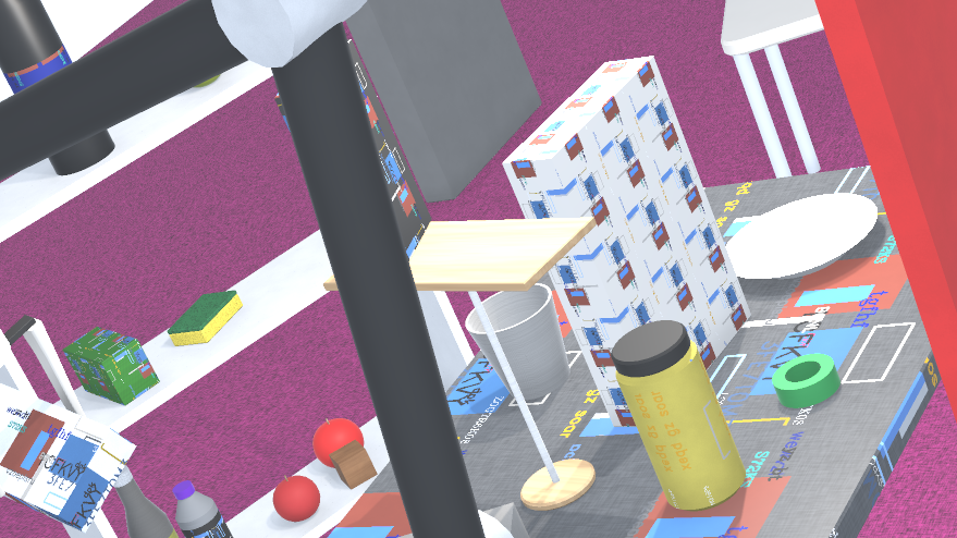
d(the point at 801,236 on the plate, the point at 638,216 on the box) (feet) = 0.9
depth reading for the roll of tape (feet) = 5.8
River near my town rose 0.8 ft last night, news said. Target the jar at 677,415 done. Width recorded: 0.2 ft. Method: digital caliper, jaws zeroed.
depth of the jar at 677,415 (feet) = 5
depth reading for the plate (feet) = 6.3
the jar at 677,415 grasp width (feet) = 0.2
